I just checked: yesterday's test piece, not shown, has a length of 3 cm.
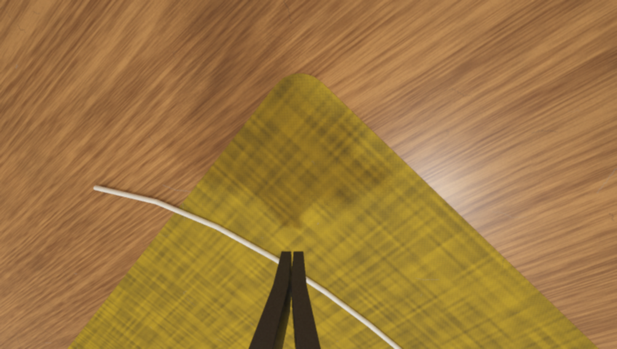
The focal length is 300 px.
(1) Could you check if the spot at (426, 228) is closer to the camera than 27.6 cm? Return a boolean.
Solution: true
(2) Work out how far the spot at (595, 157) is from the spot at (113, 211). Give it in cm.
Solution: roughly 29.2 cm
